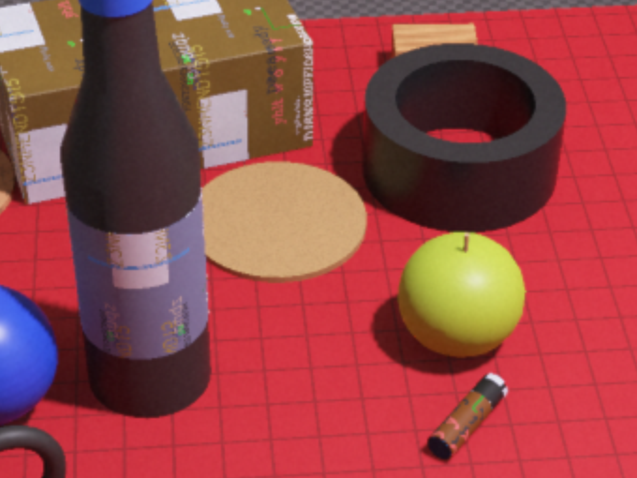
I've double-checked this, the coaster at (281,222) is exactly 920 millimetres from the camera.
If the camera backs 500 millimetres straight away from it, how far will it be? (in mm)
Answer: That comes to 1420 millimetres.
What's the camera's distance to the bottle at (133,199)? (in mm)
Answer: It's 717 millimetres away.
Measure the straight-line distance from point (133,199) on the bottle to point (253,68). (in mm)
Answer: It comes to 230 millimetres.
